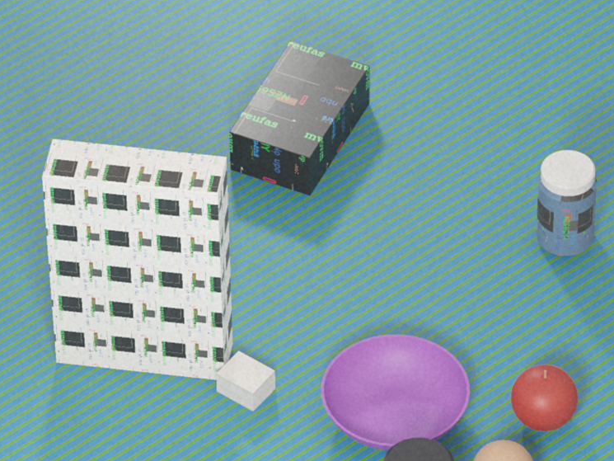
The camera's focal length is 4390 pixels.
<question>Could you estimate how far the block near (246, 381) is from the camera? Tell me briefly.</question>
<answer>About 4.71 m from the camera.</answer>
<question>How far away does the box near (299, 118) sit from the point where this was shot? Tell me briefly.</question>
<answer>Maybe 4.94 m.</answer>
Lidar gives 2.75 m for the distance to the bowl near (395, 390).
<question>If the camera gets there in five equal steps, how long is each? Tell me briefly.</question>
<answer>That comes to 0.55 m.</answer>
